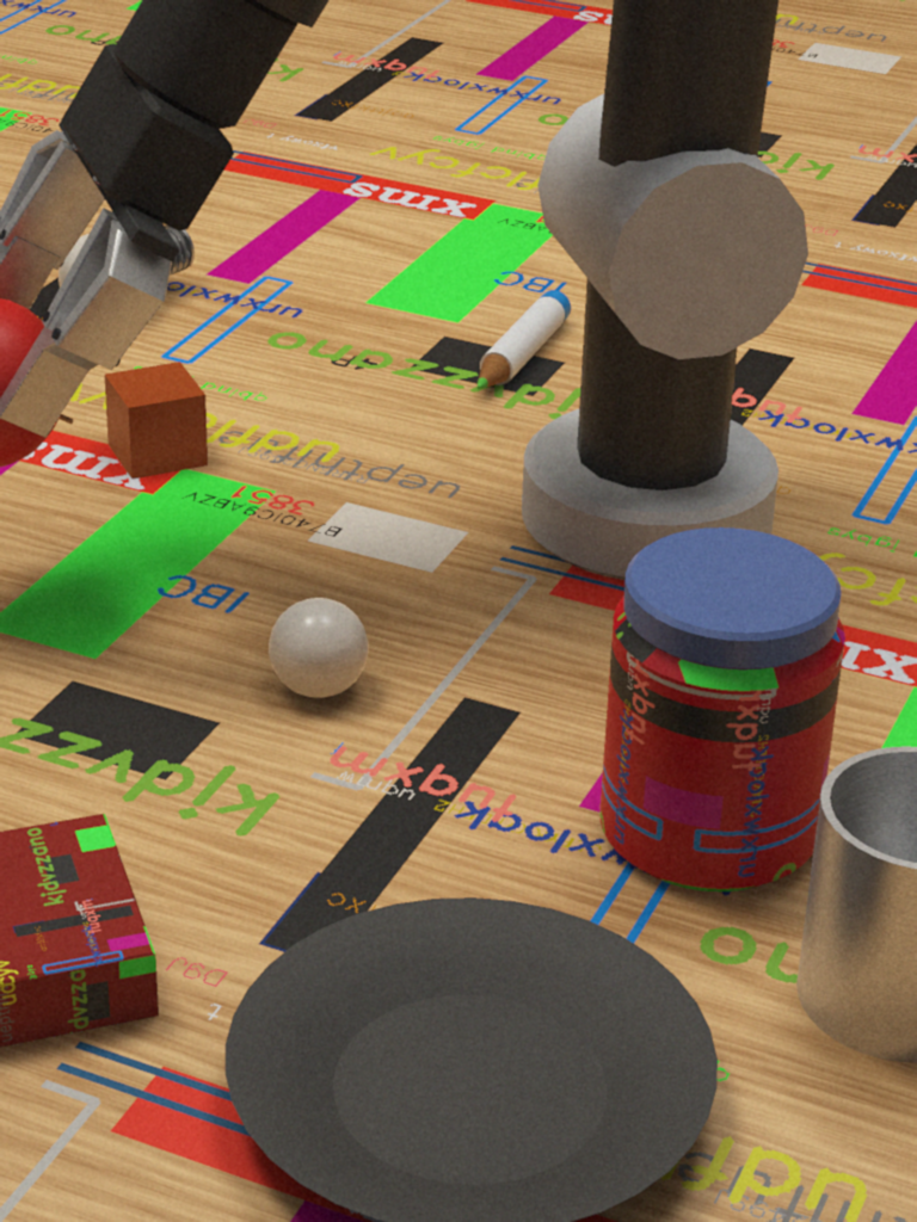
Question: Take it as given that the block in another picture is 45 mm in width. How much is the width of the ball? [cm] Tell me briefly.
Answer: Close to 3.9 centimetres.

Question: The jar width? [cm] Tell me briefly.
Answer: The jar: about 8 centimetres.

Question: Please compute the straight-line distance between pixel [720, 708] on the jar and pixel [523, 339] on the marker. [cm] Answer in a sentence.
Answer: I get 44 centimetres.

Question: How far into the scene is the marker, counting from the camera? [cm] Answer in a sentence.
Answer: The camera is 123.7 centimetres from the marker.

